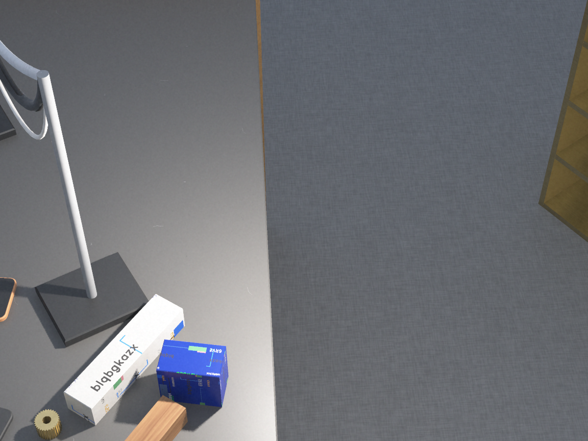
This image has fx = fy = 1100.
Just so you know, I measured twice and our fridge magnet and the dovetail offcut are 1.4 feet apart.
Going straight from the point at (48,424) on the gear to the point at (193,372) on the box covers 0.6 feet.
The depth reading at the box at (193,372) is 4.5 feet.
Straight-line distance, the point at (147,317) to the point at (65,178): 0.8 feet.
